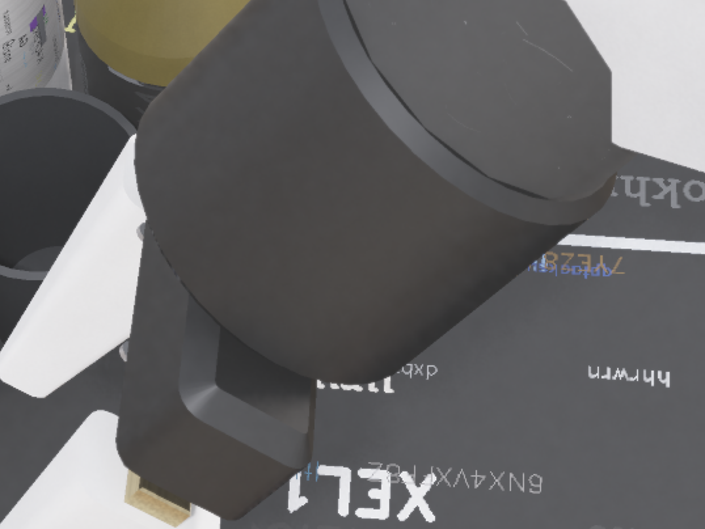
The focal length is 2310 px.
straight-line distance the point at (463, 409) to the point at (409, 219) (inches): 14.8
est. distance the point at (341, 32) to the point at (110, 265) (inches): 5
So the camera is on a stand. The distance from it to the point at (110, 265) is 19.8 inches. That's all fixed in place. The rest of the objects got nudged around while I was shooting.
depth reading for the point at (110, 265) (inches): 19.8
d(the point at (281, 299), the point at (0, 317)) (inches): 13.1
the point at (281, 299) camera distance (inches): 16.4
